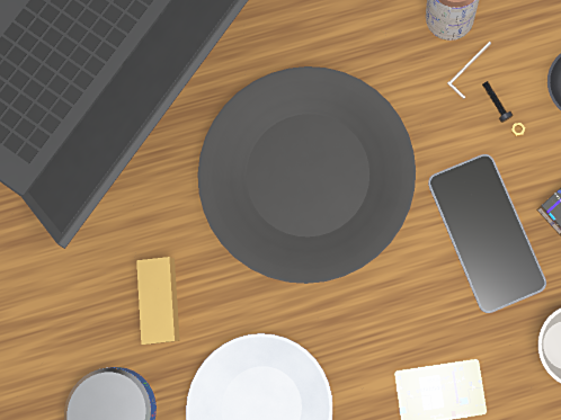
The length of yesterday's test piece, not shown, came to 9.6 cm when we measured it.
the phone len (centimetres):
15.1
